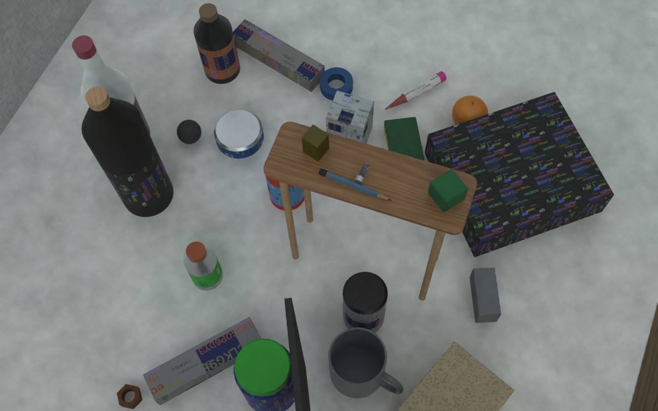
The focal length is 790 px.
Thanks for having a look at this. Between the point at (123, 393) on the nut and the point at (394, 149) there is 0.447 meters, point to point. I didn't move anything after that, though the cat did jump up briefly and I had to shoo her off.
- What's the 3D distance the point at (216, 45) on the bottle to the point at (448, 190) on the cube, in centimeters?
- approx. 42.3cm
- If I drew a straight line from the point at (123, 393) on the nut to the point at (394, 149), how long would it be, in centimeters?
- 44.7cm
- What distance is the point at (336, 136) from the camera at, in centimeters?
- approx. 79.4cm
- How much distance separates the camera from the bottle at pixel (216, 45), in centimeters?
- approx. 101.4cm
